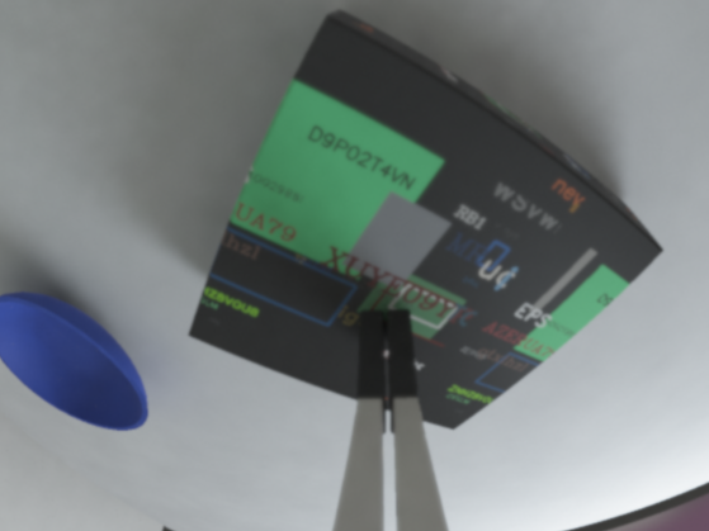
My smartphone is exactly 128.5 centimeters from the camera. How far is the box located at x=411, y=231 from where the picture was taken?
about 9.5 centimeters
